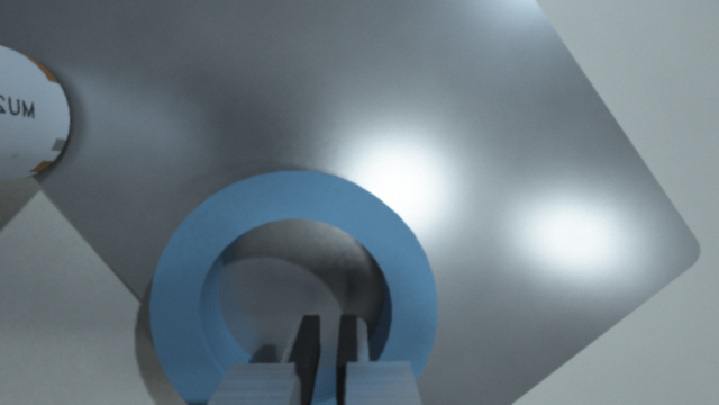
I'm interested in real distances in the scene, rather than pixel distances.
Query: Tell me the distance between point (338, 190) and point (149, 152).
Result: 8.7 cm
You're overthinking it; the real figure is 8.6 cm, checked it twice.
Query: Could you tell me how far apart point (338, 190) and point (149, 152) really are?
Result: 8.6 cm
